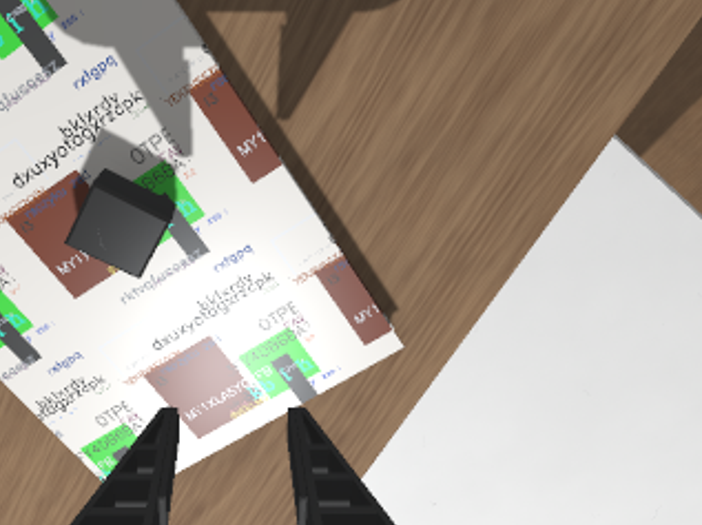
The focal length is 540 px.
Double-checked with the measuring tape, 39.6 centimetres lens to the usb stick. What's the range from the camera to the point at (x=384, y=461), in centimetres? Approximately 31.7 centimetres
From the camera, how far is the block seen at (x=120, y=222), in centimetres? Approximately 18.9 centimetres
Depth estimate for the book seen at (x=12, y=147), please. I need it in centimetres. Approximately 18.8 centimetres
